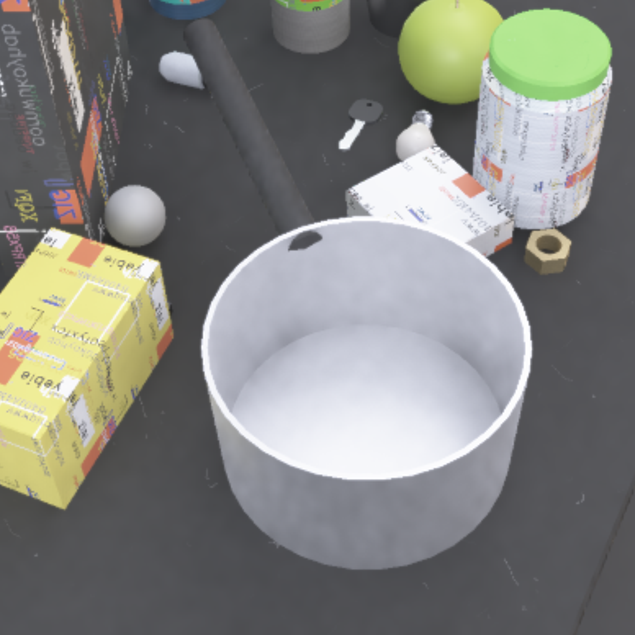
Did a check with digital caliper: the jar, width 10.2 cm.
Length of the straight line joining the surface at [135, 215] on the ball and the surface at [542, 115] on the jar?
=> 34.7 cm
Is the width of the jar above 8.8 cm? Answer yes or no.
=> yes
